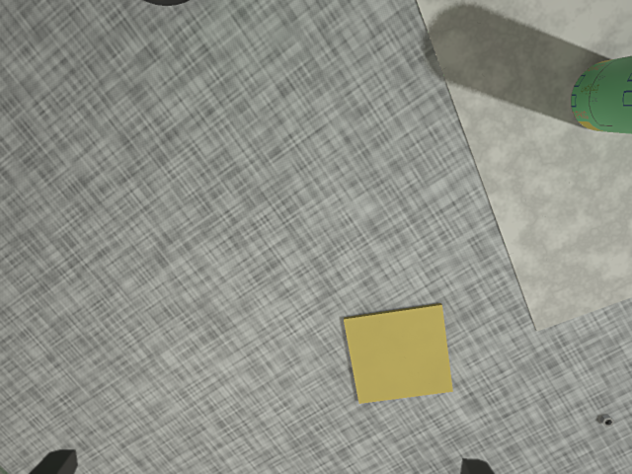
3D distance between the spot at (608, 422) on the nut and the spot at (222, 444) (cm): 38
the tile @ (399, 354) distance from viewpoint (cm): 43
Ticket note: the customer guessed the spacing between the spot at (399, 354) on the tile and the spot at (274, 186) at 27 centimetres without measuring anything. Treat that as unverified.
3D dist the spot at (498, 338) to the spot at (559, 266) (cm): 8
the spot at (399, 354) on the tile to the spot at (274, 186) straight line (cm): 19
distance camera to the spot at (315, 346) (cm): 44
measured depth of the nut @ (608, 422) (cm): 44
